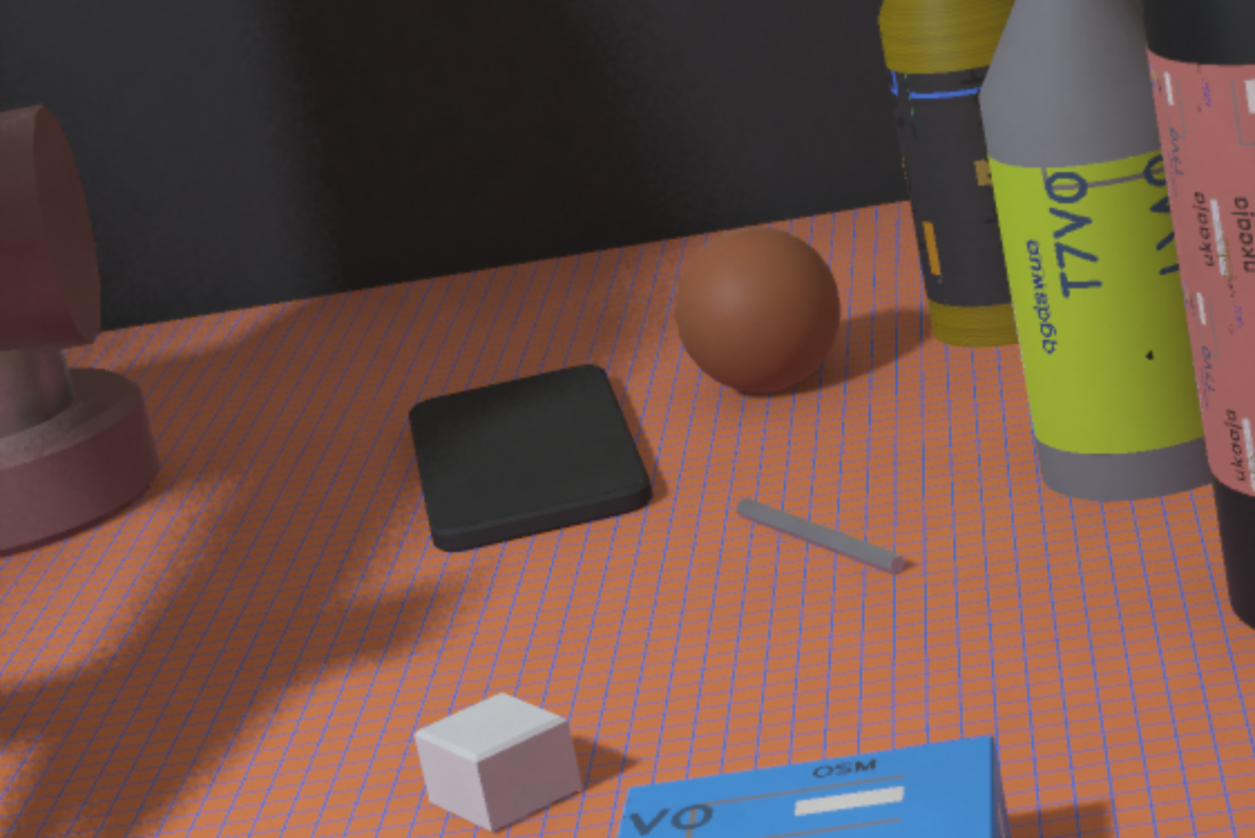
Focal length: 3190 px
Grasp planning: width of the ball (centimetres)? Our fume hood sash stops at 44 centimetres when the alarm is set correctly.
6 centimetres.

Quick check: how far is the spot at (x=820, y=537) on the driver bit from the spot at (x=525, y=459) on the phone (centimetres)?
14 centimetres.

